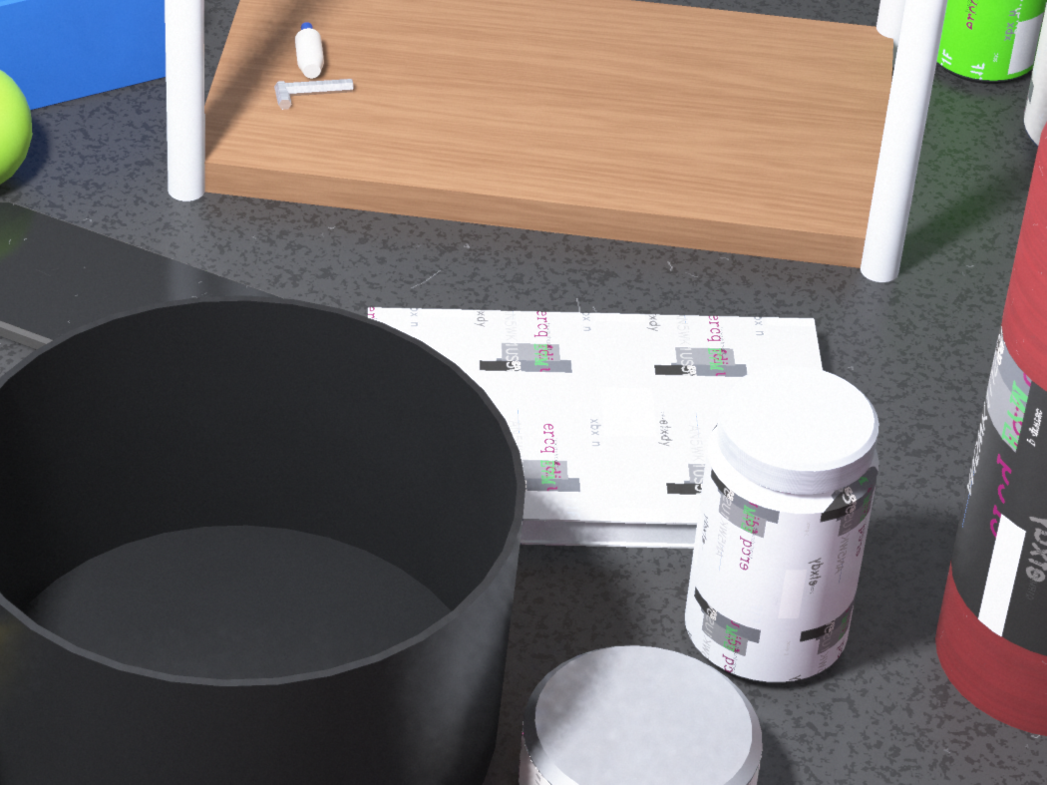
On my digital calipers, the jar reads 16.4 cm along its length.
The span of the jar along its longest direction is 16.4 cm.
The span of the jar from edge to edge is 8.2 cm.
